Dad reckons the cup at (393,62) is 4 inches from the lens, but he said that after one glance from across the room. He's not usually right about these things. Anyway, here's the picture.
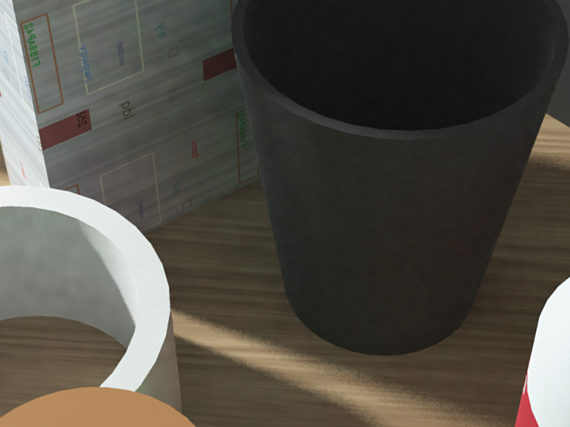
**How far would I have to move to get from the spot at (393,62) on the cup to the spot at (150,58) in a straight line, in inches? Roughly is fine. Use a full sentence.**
The straight-line distance between the spot at (393,62) on the cup and the spot at (150,58) is 3 inches.

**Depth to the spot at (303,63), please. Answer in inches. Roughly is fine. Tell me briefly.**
The depth of the spot at (303,63) is 14 inches.

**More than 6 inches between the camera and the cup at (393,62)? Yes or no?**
yes

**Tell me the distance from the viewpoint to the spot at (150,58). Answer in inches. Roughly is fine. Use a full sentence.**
The z-distance from the camera to the spot at (150,58) is 14 inches.

